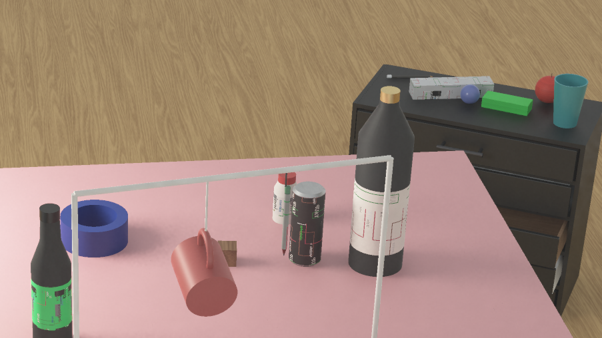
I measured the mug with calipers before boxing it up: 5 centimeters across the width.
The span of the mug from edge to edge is 5 centimeters.
